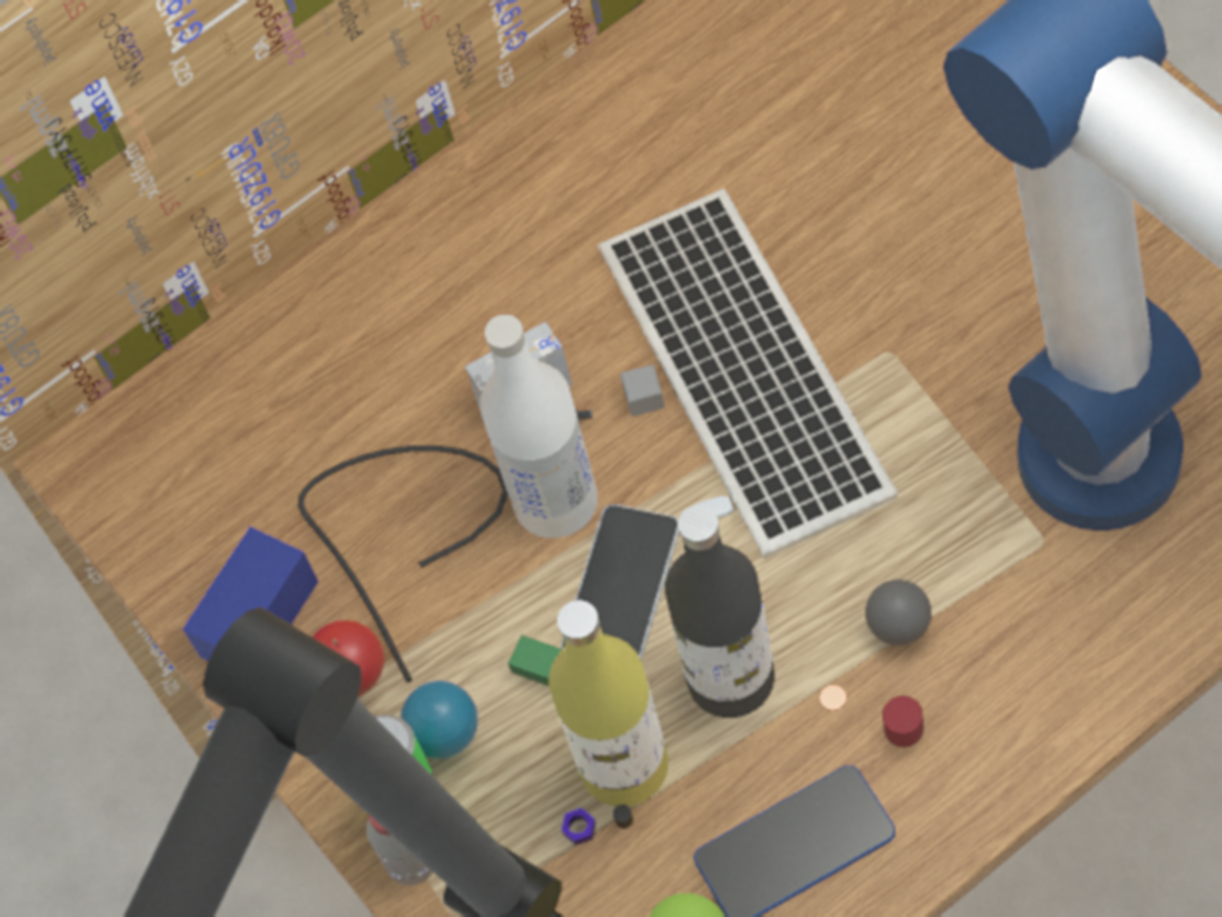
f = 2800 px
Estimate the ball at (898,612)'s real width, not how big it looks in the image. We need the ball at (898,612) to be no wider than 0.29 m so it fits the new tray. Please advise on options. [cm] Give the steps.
Depth ~ 235.8 cm
Edges: (865, 612), (930, 612)
Apparent size = 930 - 865 = 65 px
True size = depth * apparent size / focal length = 235.8 * 65 / 2800 = 5.5 cm
